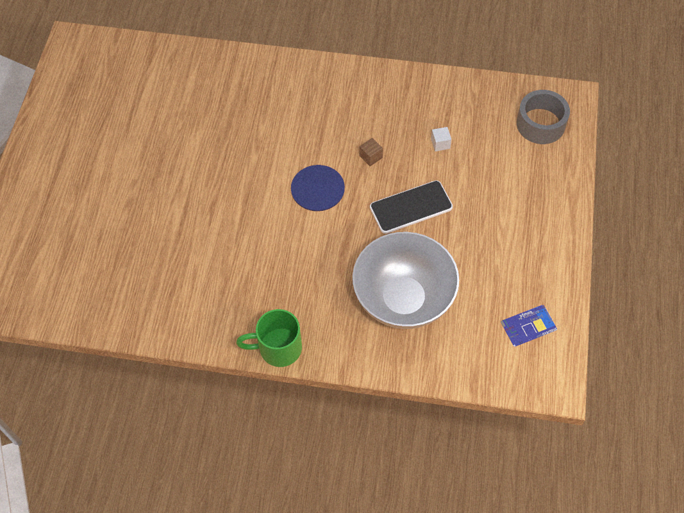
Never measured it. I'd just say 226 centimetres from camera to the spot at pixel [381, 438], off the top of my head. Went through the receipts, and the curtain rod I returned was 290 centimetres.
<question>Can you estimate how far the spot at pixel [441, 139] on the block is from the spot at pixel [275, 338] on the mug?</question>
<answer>roughly 51 centimetres</answer>
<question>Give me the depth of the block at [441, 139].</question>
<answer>roughly 188 centimetres</answer>
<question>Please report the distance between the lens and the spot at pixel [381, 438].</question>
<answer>roughly 245 centimetres</answer>
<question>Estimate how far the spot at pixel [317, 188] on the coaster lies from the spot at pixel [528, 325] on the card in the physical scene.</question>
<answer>roughly 47 centimetres</answer>
